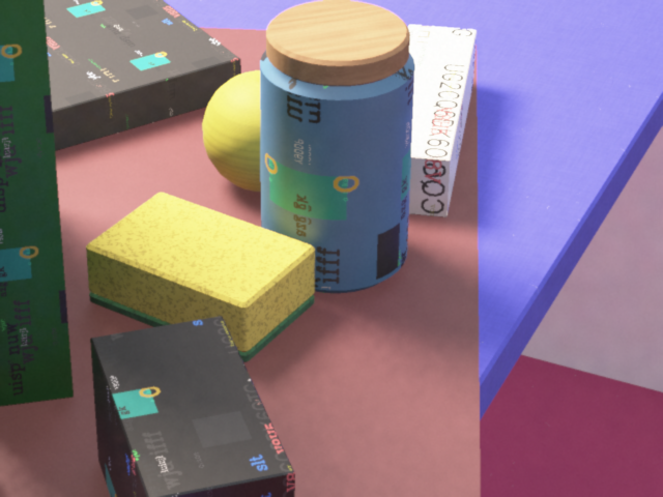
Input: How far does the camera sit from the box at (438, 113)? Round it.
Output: approximately 114 cm
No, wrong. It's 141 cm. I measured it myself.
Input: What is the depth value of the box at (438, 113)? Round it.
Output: 141 cm
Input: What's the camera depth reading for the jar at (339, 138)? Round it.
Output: approximately 122 cm
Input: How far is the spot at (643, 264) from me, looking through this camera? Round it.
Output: approximately 245 cm
